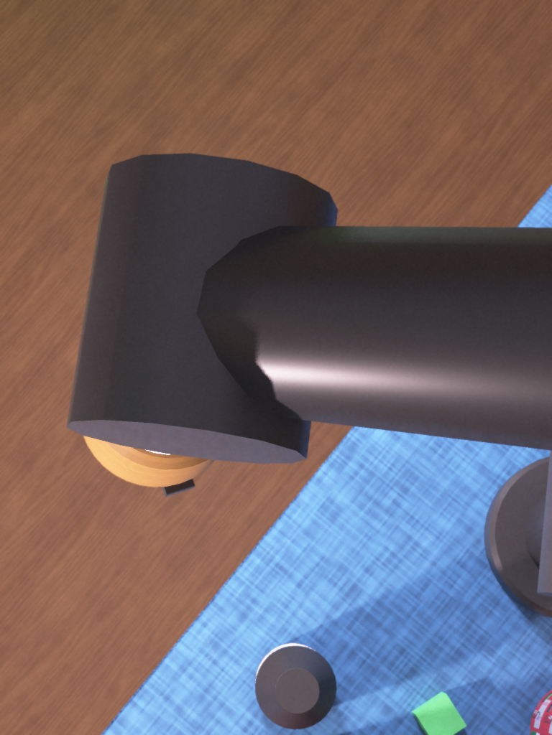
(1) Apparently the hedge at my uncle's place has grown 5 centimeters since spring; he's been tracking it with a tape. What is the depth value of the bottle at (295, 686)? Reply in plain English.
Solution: Close to 93 centimeters.
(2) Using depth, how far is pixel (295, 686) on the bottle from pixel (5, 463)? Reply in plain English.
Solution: It comes to 122 centimeters.
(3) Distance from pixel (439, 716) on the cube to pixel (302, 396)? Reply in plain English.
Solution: 62 centimeters
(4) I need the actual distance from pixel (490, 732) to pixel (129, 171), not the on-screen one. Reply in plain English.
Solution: Just about 69 centimeters.
